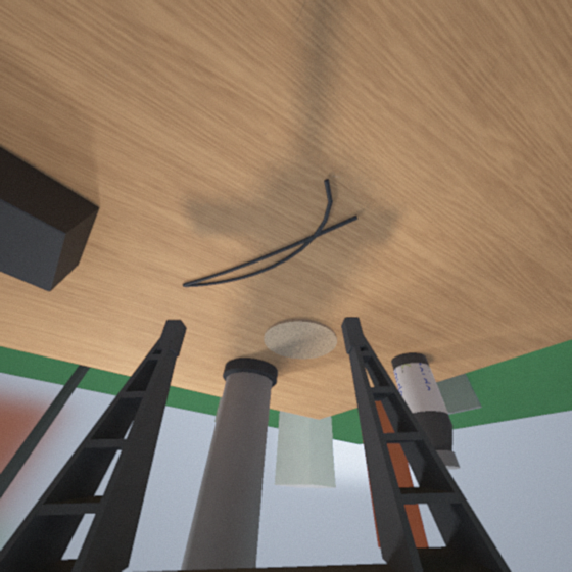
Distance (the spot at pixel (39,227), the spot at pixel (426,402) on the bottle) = 38.7 cm
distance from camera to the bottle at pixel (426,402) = 26.2 cm
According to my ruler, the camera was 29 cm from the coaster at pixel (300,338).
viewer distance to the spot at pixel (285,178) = 15 cm
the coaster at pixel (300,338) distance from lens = 29 cm
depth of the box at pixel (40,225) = 14.5 cm
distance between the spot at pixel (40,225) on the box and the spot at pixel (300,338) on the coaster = 25.4 cm
